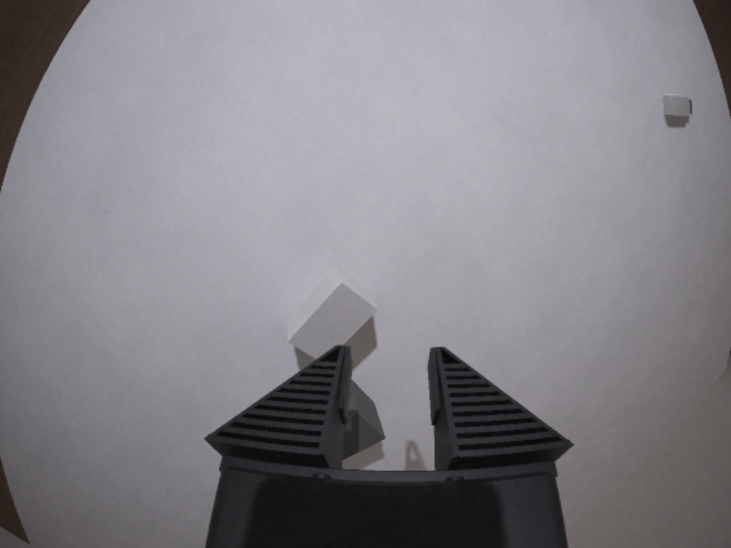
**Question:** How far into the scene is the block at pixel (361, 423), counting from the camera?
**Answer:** 0.182 metres

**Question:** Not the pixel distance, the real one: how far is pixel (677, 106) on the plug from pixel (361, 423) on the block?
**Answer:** 0.345 metres

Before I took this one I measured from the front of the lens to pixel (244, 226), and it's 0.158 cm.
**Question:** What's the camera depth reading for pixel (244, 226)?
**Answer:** That 0.158 cm doesn't fit this picture. I'd estimate 0.158 metres.

